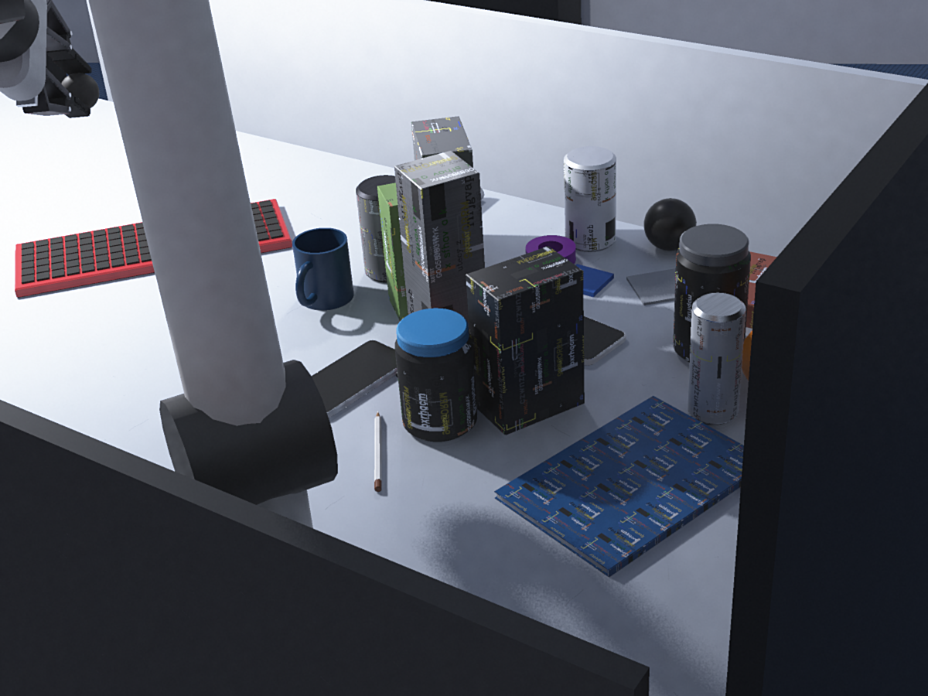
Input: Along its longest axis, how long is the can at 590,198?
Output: I'd say 0.13 m.
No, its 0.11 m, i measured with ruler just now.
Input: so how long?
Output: 0.11 m.
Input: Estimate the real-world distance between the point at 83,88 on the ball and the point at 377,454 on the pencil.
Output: It comes to 0.4 m.
